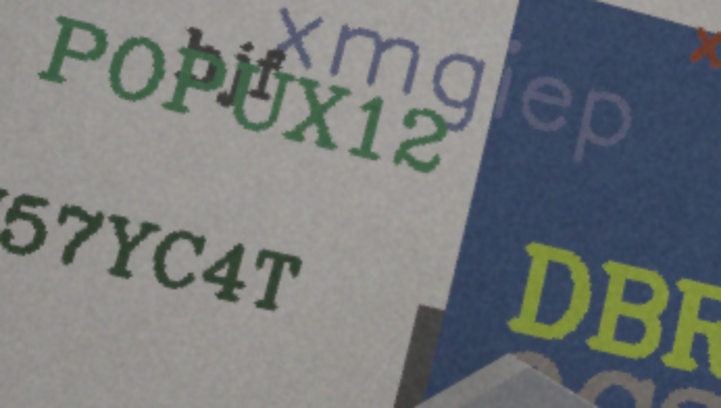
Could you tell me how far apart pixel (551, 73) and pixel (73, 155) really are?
80 mm

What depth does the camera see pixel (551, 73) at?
156 mm

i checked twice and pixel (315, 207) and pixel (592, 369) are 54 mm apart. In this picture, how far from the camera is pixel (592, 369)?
152 mm

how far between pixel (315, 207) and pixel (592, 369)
54 mm

